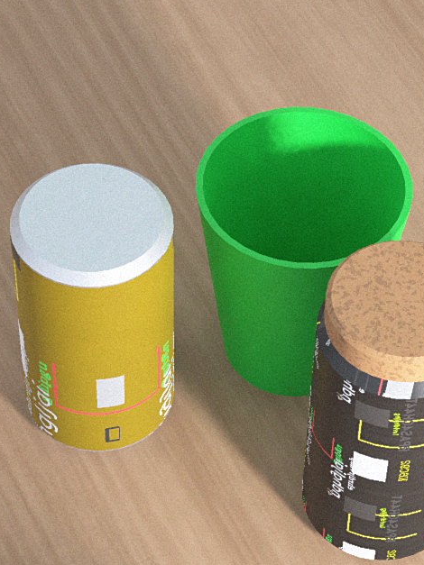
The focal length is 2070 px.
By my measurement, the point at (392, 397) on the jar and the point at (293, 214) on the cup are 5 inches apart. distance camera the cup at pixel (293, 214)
~27 inches.

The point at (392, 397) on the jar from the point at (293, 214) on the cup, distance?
5 inches.

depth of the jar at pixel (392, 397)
~22 inches.

